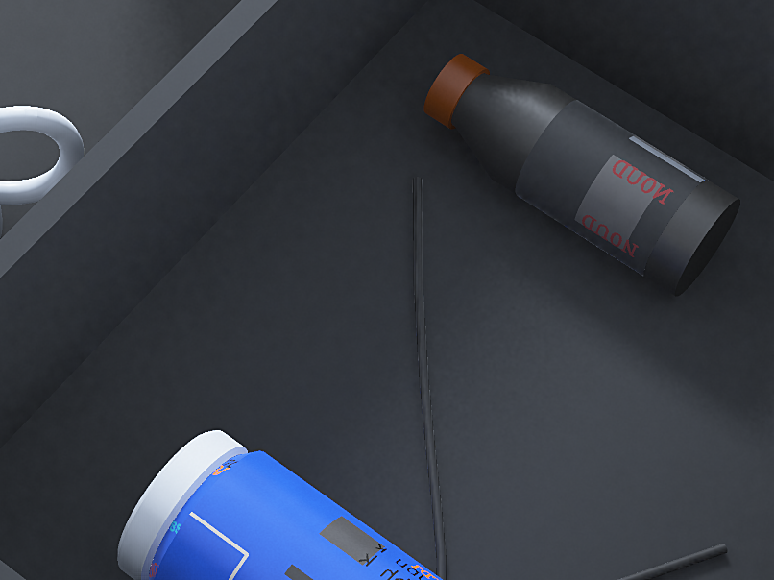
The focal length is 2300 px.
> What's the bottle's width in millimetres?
My estimate is 46 mm.
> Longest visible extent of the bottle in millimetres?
About 136 mm.
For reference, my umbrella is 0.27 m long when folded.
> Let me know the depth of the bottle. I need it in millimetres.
Its depth is about 942 mm.
